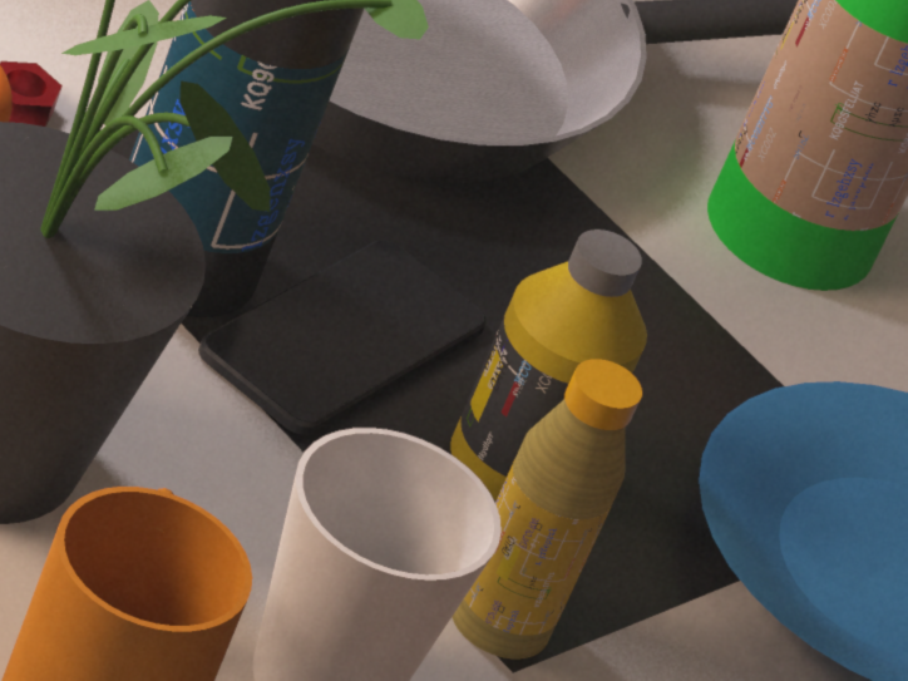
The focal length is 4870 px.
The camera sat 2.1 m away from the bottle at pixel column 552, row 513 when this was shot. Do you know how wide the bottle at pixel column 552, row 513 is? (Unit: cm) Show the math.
Distance = 210.0 cm (as stated)
Edge pixels: (502, 485), (599, 529)
Size in pixels = sqrt((599 - 502)**2 + (529 - 485)**2) = 107 px
True size = distance * size in pixels / focal length = 210.0 * 107 / 4870 = 4.6 cm
